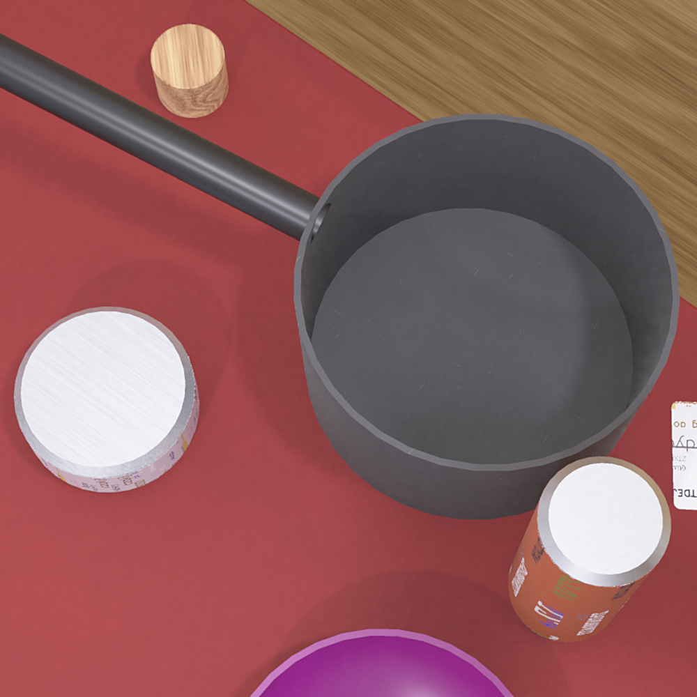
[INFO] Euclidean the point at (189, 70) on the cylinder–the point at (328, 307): 13.9 centimeters
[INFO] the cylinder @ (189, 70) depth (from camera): 83.1 centimeters
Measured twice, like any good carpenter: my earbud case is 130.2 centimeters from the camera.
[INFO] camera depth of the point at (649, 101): 105.6 centimeters
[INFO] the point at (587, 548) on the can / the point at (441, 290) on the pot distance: 21.2 centimeters
